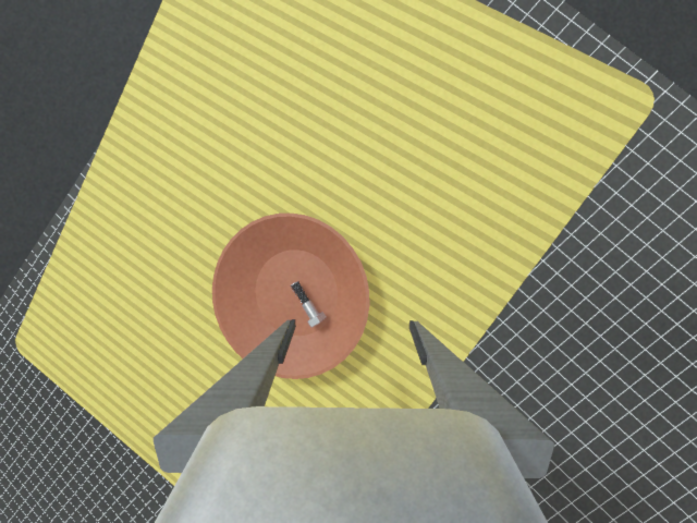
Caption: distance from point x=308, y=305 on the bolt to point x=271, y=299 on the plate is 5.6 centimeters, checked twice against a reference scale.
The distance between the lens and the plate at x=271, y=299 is 37.2 centimeters.
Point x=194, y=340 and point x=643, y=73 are 57.9 centimeters apart.
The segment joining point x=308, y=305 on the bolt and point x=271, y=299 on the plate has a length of 5.6 centimeters.
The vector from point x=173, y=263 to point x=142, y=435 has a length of 25.7 centimeters.
